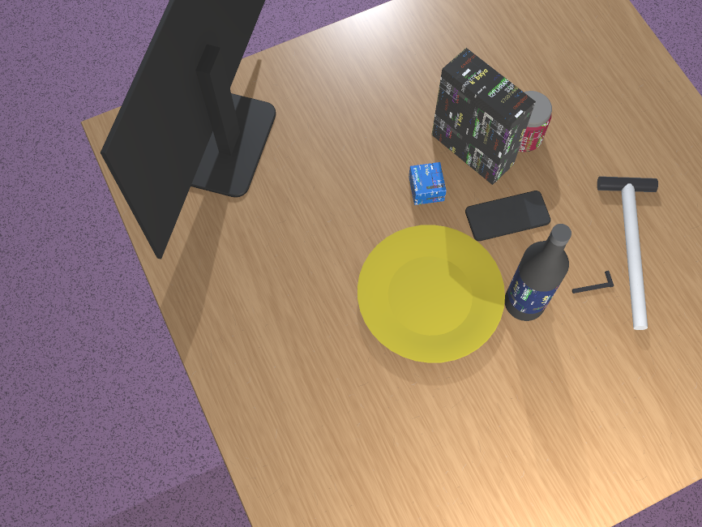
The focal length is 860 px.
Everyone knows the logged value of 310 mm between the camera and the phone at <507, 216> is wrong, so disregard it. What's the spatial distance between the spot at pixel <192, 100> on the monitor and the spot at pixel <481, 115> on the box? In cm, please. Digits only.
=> 50
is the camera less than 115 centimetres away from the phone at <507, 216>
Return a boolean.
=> False
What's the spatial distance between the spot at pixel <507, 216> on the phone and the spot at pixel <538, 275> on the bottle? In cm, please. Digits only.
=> 27
